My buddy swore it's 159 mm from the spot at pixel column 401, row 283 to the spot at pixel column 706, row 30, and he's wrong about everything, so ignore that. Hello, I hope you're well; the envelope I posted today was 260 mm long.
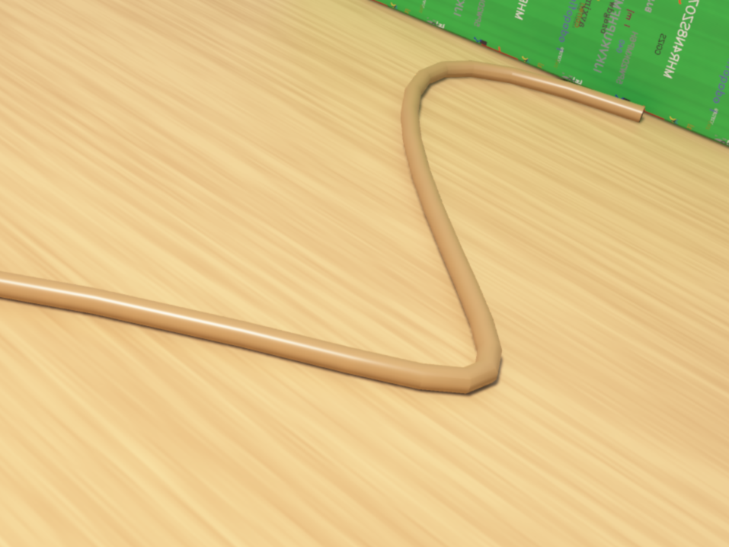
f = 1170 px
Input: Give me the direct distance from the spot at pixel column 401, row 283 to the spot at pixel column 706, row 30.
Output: I get 157 mm.
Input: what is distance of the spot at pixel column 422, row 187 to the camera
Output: The depth is 309 mm.
